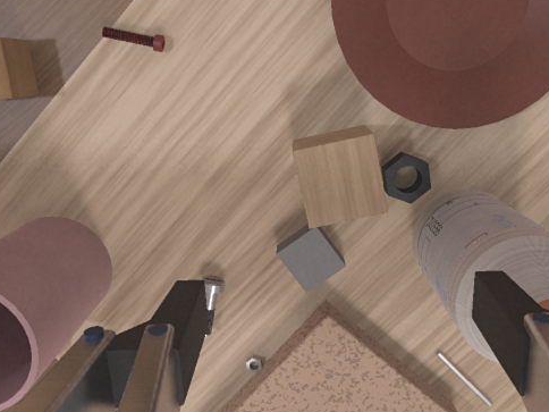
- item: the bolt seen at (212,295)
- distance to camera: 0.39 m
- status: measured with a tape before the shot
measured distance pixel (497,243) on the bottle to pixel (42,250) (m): 0.26
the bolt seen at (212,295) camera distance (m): 0.39
